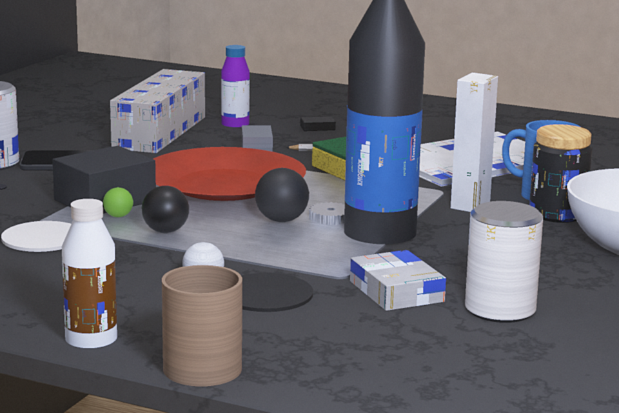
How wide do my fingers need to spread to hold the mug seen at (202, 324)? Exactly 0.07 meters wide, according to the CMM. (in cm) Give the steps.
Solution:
Actual span = 7.0 cm (as stated)
No estimate is needed, so the answer is 7.0 cm.
